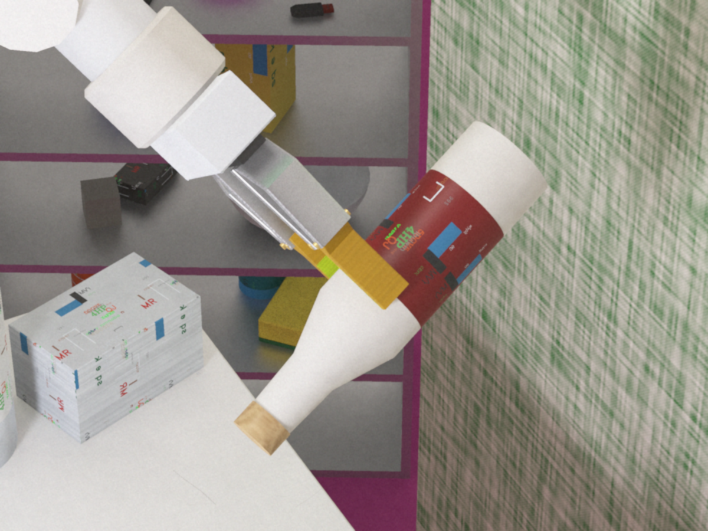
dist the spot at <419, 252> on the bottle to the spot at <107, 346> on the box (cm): 38
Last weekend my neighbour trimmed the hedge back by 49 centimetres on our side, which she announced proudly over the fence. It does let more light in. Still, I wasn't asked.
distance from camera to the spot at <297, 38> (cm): 248
